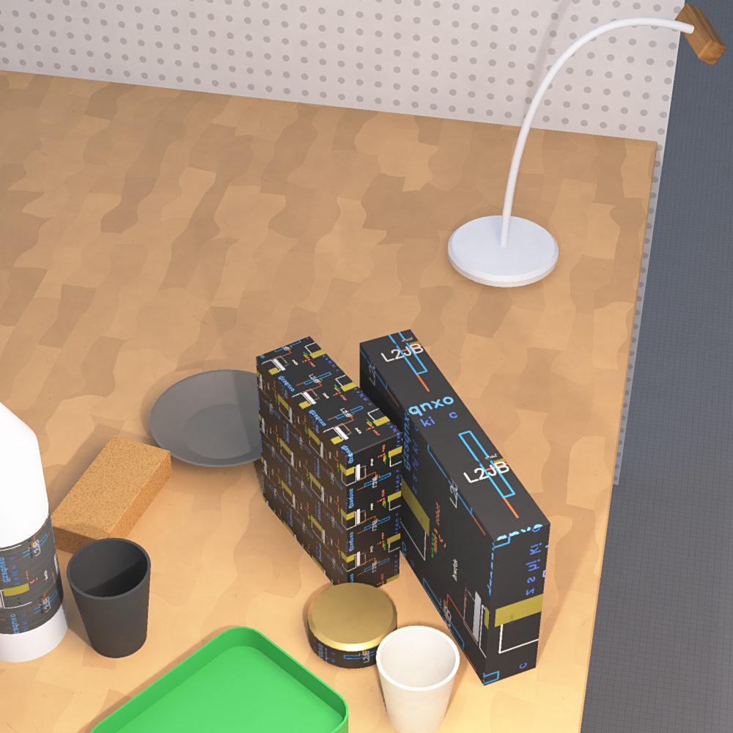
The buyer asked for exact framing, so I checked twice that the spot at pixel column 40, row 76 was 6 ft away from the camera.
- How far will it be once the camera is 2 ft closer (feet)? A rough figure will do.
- 4 ft
